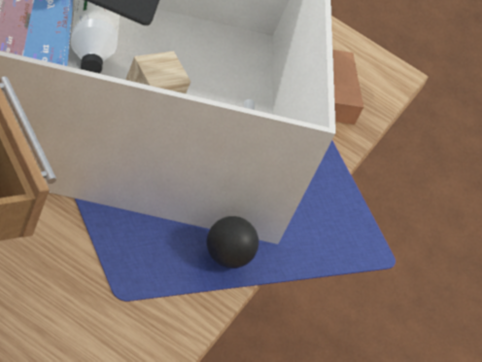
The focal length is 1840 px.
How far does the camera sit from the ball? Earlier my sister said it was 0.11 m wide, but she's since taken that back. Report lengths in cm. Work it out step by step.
Physical span: about 6.4 cm
Edges: (214, 224), (250, 260)
Apparent span = sqrt((250 - 214)^2 + (260 - 224)^2) = 51 px
Depth = focal length * physical span / apparent span = 1840 * 6.4 / 51 = 230.9 cm
